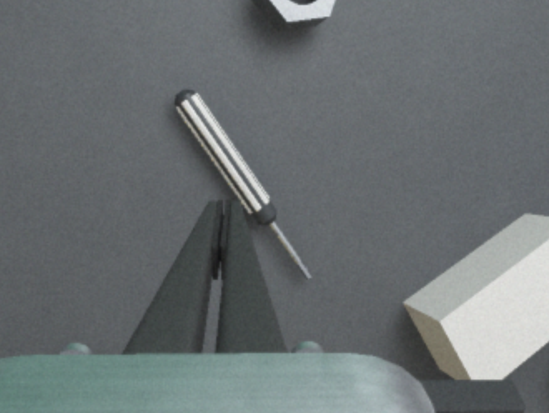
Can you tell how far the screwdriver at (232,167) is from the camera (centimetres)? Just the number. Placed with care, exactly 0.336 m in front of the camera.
33.6
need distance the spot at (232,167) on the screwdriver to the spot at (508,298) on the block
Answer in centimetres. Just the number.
19.8
